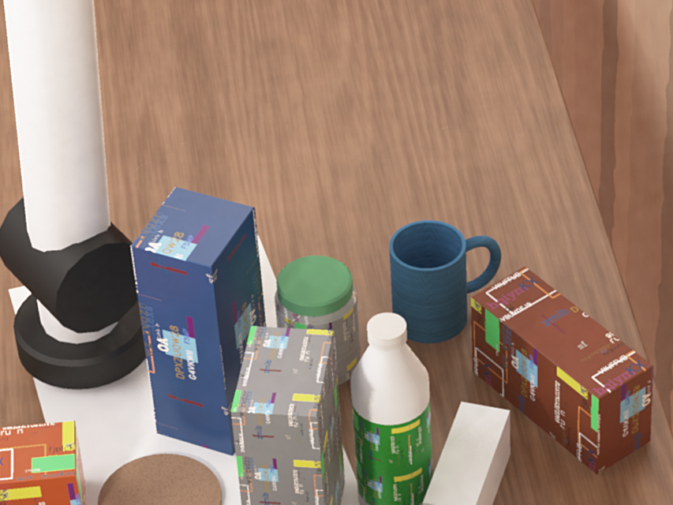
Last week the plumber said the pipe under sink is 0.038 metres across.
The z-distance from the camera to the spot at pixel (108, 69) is 2.54 metres.
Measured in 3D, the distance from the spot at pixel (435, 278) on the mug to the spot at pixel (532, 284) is 0.09 metres.
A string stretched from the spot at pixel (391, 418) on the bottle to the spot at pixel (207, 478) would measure 0.2 metres.
